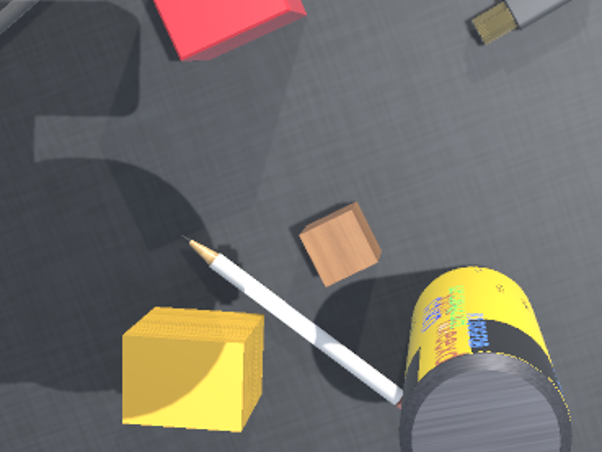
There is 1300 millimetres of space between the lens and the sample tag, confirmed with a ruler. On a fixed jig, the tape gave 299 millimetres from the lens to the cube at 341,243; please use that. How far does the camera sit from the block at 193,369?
~296 millimetres

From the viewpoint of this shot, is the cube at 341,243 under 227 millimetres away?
no

